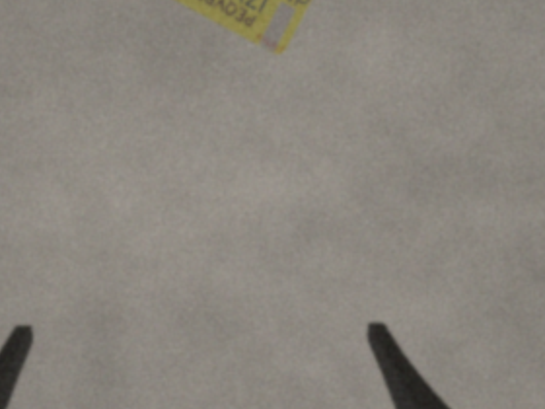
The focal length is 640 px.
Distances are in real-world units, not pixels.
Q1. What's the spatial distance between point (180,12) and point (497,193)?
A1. Approximately 12.9 centimeters.

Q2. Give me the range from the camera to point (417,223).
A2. Approximately 23.1 centimeters.

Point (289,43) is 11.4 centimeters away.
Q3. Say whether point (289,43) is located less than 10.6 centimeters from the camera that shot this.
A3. No.

